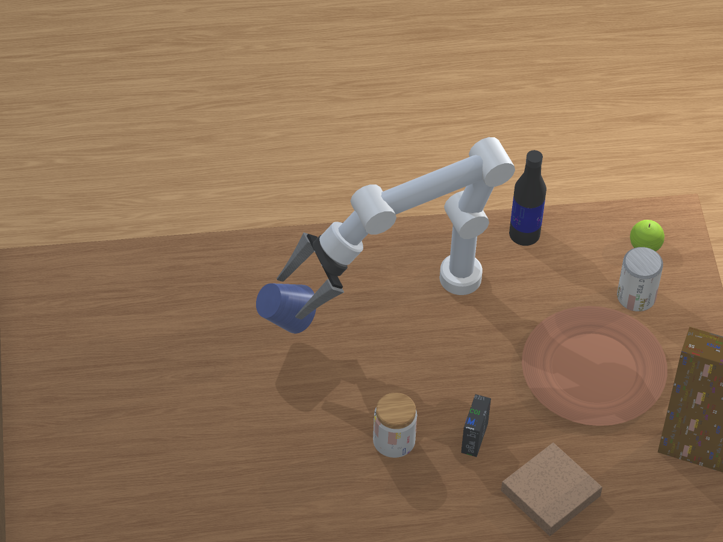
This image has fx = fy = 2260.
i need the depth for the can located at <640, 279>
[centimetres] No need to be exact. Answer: 415 centimetres
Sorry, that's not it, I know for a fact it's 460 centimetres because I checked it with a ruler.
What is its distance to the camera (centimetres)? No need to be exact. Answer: 460 centimetres
